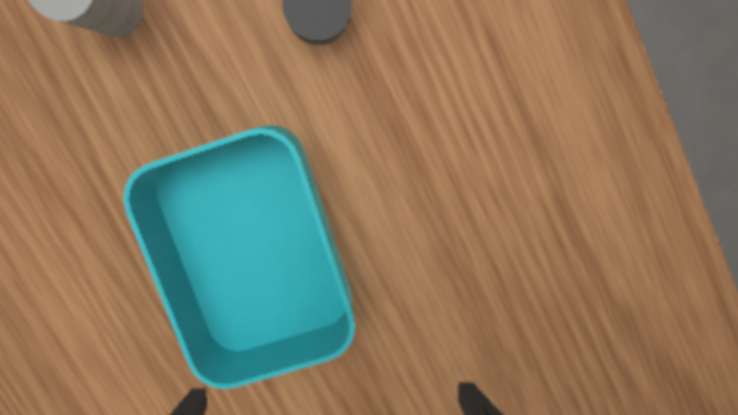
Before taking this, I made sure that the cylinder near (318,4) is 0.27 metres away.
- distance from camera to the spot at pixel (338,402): 0.35 metres
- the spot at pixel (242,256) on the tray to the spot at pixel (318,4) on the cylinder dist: 0.16 metres
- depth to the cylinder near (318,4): 0.27 metres
